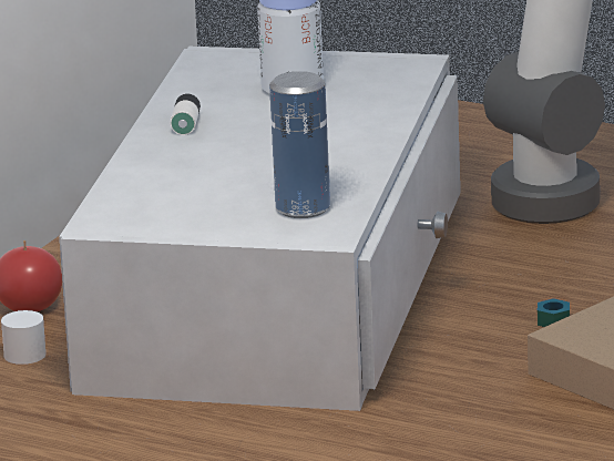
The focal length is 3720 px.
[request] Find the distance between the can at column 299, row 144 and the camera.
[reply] 3.54 meters
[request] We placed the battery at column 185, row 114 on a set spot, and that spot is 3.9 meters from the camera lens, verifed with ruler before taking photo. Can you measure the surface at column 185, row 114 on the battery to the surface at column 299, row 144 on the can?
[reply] 0.27 meters
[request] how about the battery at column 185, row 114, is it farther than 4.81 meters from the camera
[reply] nope
